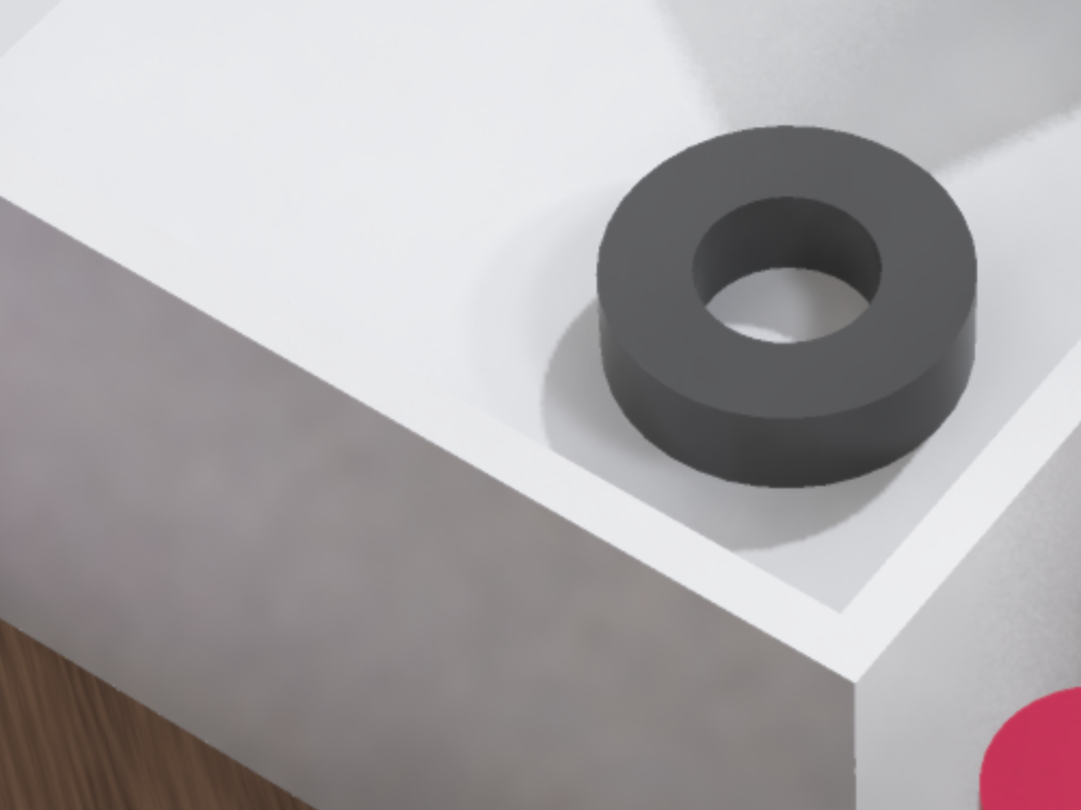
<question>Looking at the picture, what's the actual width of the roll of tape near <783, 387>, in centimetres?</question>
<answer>6.3</answer>
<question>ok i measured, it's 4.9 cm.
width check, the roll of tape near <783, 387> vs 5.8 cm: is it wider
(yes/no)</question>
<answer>no</answer>
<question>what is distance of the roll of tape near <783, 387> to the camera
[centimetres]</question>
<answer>73.1</answer>
